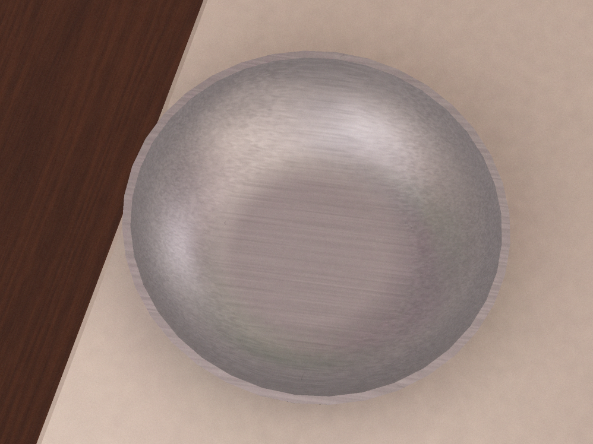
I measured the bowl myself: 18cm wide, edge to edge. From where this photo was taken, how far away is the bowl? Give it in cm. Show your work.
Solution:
Physical size ≈ 18.0 cm (from the question)
Edge pixels: (122, 218), (509, 236)
Size in the image = √((509 − 122)² + (236 − 218)²) = 387 px
Focal length ≈ 1790 px
Distance = focal length × physical size ÷ size in the image = 1790 × 18.0 ÷ 387 = 83.3 cm
